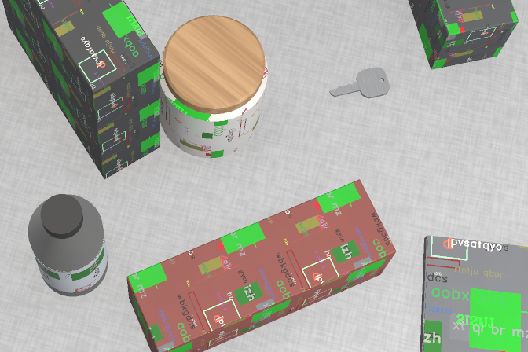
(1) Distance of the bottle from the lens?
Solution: Somewhere near 91 cm.
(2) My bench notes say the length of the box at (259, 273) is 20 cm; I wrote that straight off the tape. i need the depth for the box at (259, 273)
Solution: The depth is 93.9 cm.
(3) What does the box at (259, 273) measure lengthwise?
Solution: It's 20 cm long.
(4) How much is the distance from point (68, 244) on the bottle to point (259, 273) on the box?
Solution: It comes to 14.8 cm.
